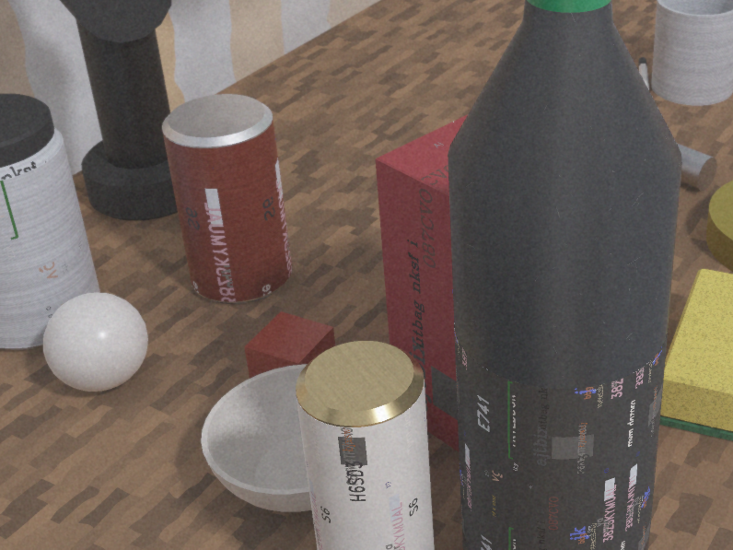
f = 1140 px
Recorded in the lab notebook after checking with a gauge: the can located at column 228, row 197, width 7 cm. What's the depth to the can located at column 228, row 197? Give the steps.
Real size = 7.0 cm (given)
Endpoints: (177, 208), (282, 189)
Apparent size = √((282 - 177)² + (208 - 189)²) = 107 px
Distance = focal length × real size / apparent size = 1140 × 7.0 / 107 = 74.6 cm
